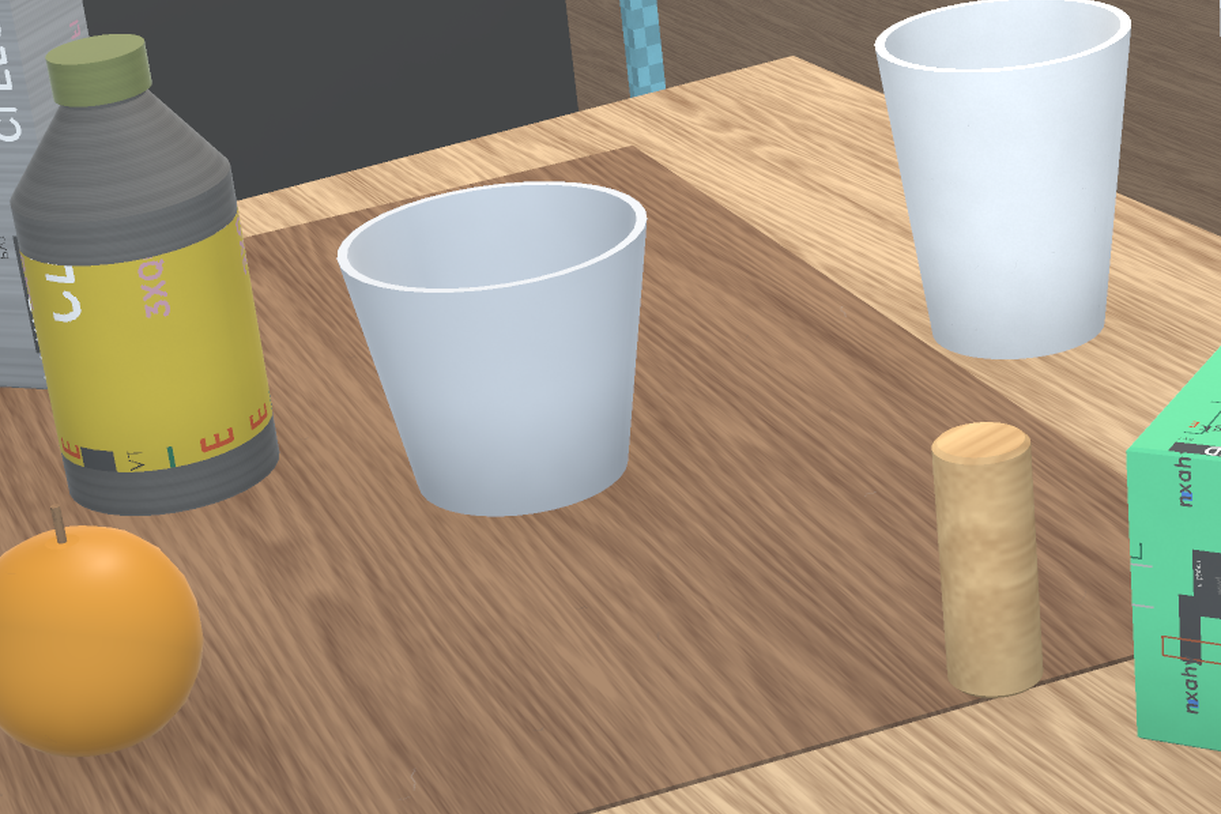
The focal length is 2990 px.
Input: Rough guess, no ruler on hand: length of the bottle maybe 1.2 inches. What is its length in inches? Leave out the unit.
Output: 5.7
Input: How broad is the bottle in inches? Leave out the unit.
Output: 2.6
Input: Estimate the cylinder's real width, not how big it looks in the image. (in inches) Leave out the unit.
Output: 0.9
